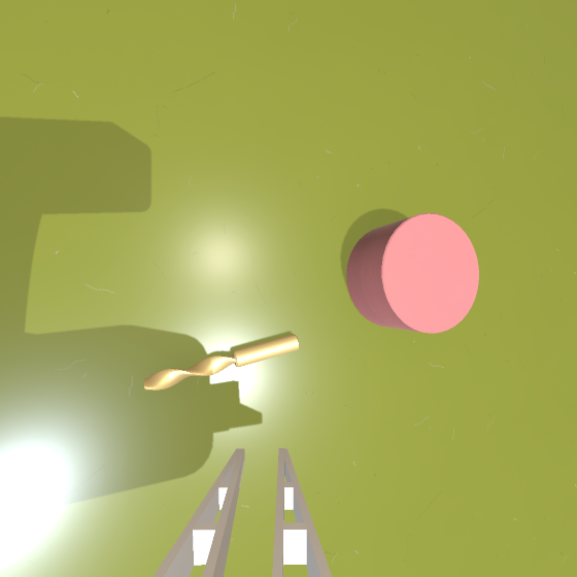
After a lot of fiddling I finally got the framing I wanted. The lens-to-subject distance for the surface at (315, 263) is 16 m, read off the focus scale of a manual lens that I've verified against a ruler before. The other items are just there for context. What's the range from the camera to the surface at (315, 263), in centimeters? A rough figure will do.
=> Roughly 16 cm. The 16 m figure must have the wrong number or unit.
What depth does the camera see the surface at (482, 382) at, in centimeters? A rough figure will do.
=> 19 cm.
